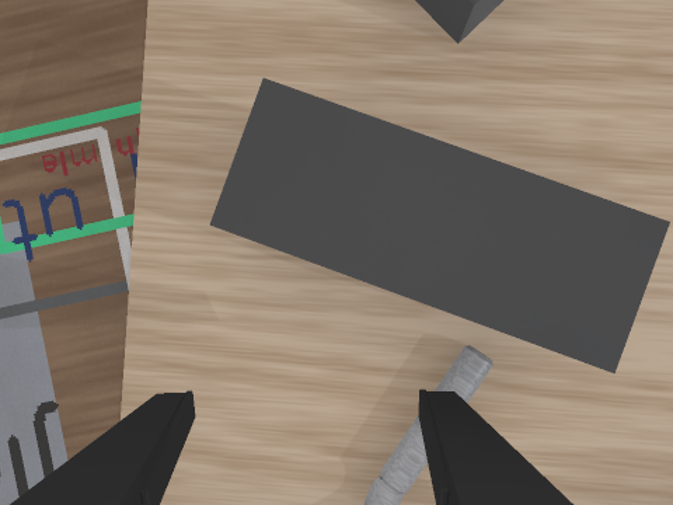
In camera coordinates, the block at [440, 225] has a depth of 13.4cm.
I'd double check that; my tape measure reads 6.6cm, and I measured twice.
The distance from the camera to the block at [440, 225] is 6.6cm.
